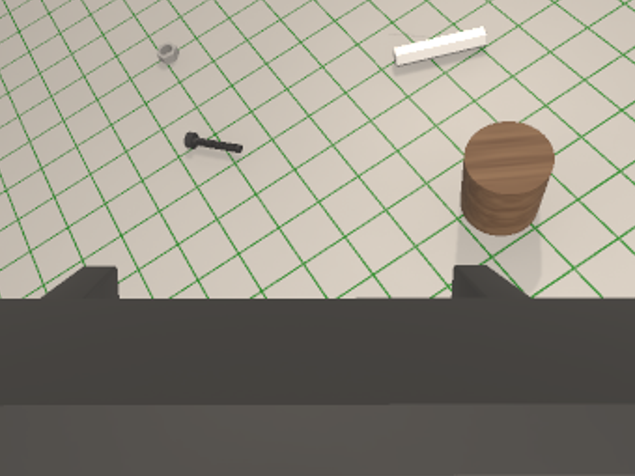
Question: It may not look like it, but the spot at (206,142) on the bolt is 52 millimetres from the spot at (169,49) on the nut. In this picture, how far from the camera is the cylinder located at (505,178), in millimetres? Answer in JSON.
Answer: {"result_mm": 153}

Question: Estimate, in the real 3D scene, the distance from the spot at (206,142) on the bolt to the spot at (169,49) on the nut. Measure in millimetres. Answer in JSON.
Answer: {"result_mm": 52}

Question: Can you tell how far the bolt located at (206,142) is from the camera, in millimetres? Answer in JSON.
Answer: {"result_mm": 201}

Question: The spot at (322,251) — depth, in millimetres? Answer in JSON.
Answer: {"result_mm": 182}

